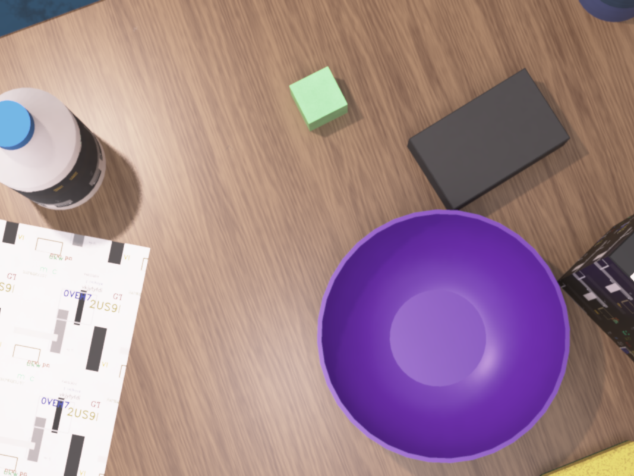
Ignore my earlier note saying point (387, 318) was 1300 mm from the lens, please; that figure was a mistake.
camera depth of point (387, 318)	1057 mm.
